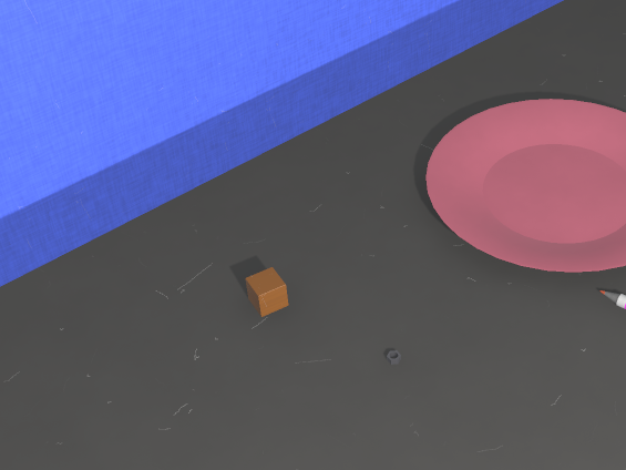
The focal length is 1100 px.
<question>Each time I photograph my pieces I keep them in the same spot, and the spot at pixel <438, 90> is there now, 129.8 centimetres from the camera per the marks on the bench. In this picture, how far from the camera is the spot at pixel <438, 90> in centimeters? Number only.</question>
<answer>129.8</answer>
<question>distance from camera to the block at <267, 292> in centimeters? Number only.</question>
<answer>103</answer>
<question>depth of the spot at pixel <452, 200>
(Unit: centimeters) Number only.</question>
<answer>112.5</answer>
